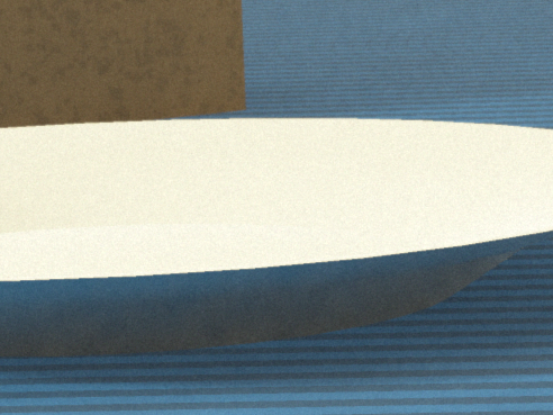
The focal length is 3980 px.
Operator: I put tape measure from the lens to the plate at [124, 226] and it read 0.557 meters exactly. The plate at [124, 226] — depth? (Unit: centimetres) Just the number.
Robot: 55.7
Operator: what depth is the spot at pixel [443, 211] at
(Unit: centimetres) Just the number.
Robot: 53.8
